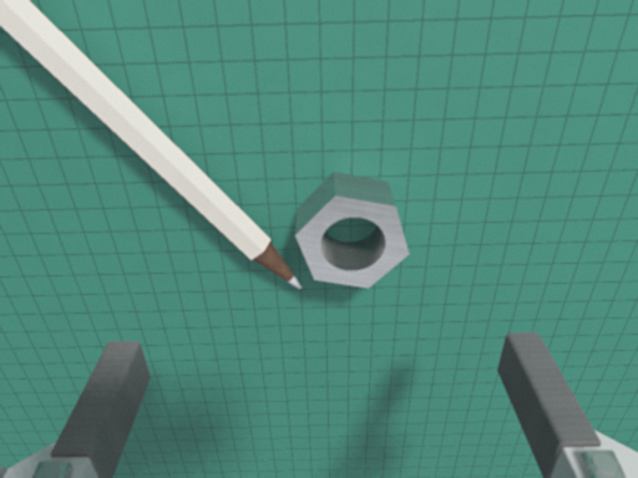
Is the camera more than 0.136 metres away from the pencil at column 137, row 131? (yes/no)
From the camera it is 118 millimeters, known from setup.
No
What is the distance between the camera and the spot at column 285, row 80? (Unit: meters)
0.12 metres
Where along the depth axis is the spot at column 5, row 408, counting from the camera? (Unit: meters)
0.19 metres
